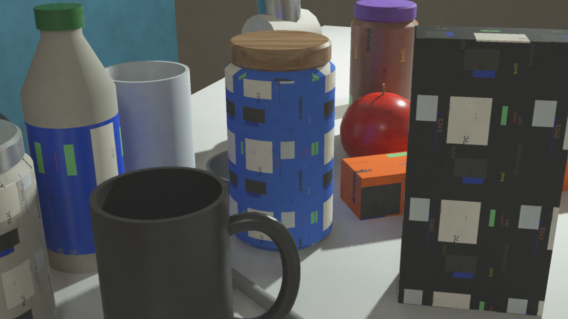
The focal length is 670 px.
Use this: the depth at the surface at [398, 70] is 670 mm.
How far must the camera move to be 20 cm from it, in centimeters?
47 cm

